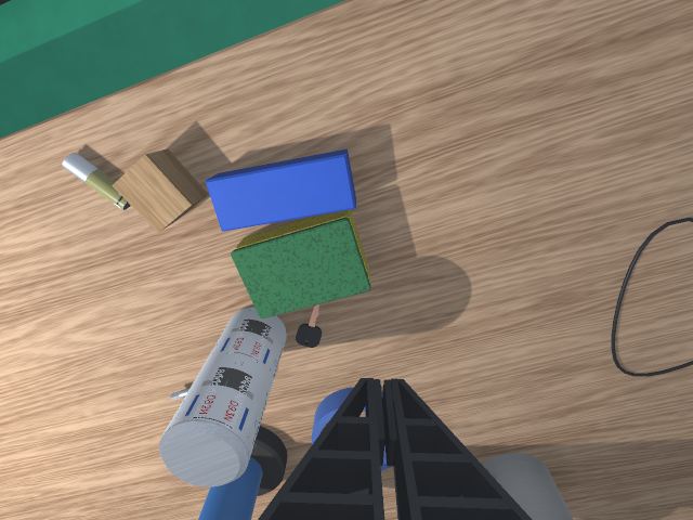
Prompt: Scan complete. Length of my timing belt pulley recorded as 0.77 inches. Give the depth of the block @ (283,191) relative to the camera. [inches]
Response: The depth of the block @ (283,191) is 10.3 inches.

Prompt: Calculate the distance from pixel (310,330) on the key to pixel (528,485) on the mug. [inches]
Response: A string stretched from pixel (310,330) on the key to pixel (528,485) on the mug would measure 10.1 inches.

